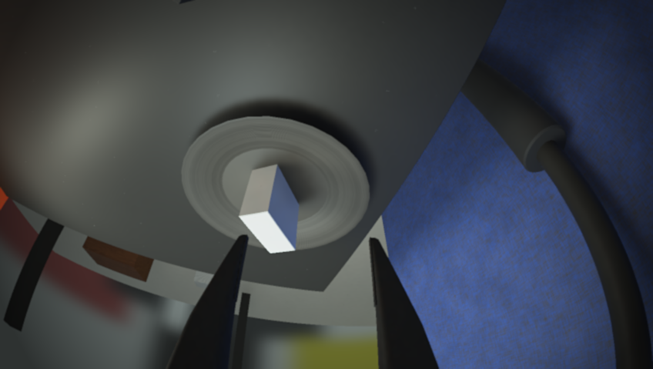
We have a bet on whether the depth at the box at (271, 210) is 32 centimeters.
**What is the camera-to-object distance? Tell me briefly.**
The box at (271, 210) is at a depth of 26.6 centimeters.

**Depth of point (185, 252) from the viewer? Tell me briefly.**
Relative to the camera, point (185, 252) sits at a depth of 49.4 centimeters.

